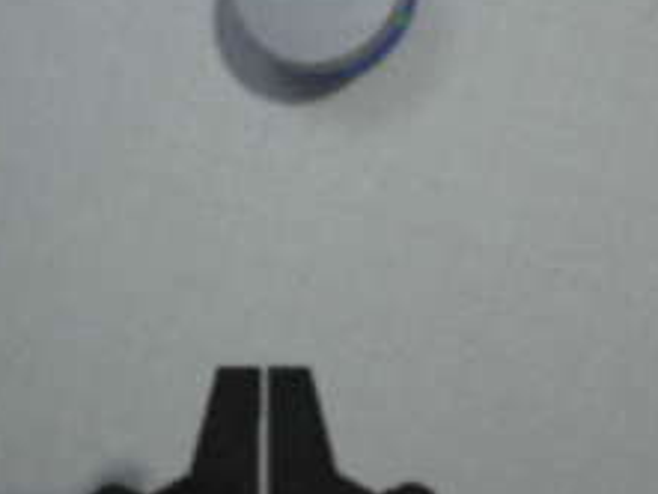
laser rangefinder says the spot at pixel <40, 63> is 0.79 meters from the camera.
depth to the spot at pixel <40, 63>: 0.79 meters
